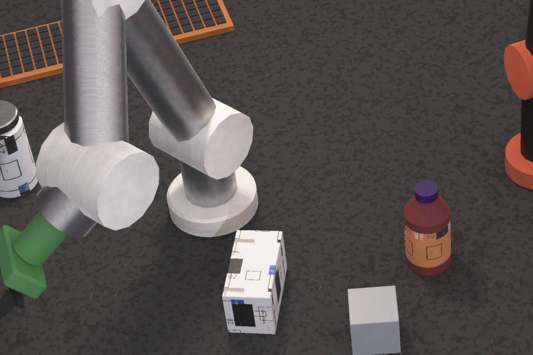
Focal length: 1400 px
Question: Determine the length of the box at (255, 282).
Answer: around 0.14 metres

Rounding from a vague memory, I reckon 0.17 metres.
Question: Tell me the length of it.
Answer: around 0.14 metres

